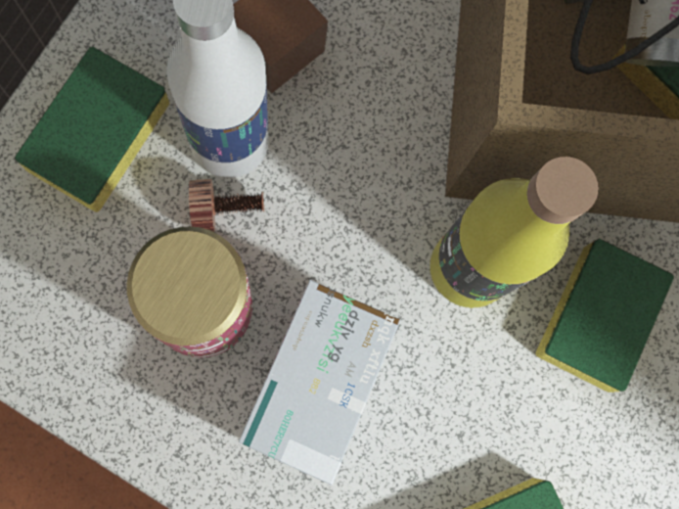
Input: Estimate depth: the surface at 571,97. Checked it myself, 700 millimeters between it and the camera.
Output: 700 millimeters.
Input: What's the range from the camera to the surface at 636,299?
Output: 646 millimeters.
